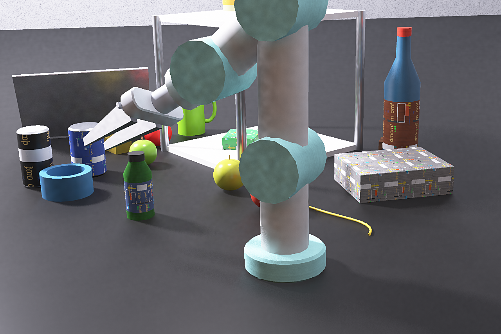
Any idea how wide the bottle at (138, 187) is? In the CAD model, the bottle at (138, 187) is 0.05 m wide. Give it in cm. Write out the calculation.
True size ~ 5.0 cm (given)
No estimate is needed, so the answer is 5.0 cm.
